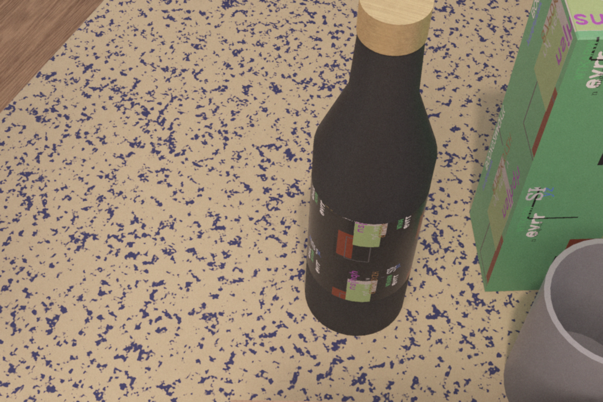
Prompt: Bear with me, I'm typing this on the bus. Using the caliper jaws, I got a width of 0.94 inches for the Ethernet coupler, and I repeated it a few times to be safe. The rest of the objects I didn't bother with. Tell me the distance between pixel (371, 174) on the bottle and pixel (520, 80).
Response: 4.2 inches.

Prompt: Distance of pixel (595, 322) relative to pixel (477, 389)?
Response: 3 inches.

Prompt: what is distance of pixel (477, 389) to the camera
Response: 20.6 inches.

